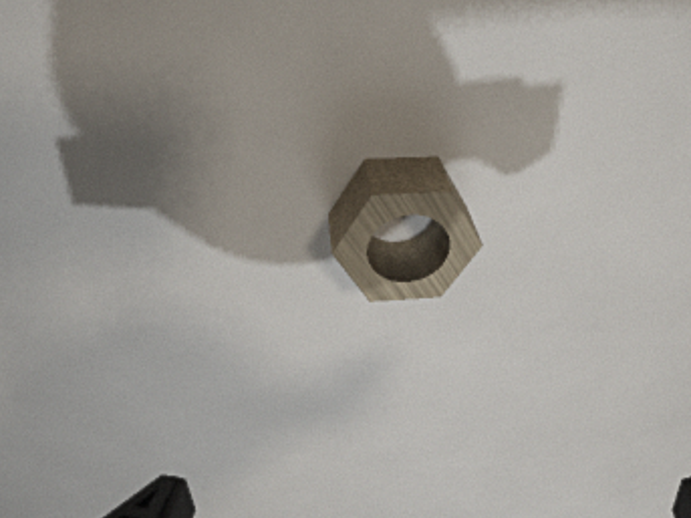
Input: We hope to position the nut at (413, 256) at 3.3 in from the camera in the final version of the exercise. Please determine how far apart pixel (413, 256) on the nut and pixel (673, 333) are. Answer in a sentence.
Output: The distance from pixel (413, 256) on the nut to pixel (673, 333) is 4.4 in.
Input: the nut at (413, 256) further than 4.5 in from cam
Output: Yes
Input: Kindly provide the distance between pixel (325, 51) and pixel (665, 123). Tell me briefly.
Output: As the crow flies, pixel (325, 51) to pixel (665, 123) is 3.7 in.
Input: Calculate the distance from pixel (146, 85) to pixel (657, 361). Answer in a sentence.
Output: Measured in 3D, the distance from pixel (146, 85) to pixel (657, 361) is 7.8 in.
